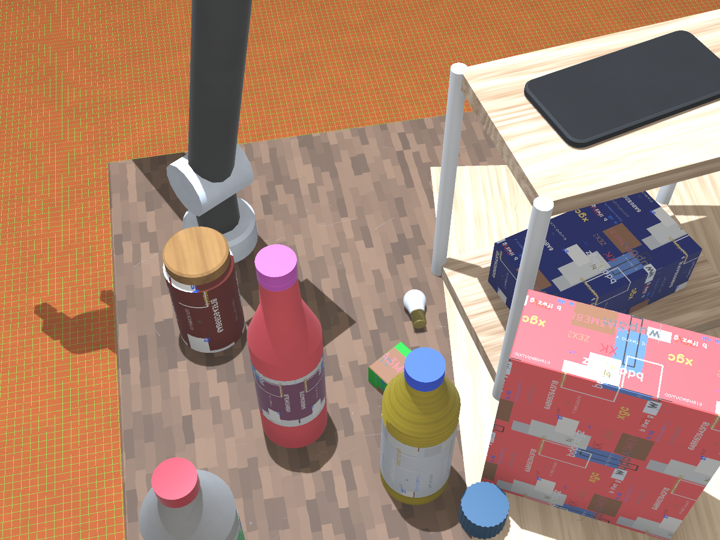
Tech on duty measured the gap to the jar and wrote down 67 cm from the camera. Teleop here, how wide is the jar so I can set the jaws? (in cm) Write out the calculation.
Distance from the camera = 67.0 cm (from the question)
Edges: (170, 298), (237, 281)
Span in pixels = √((237 − 170)² + (298 − 281)²) = 69 px
Focal length ≈ 920 px
True span = distance from the camera × span in pixels / focal length = 67.0 × 69 / 920 = 5.0 cm
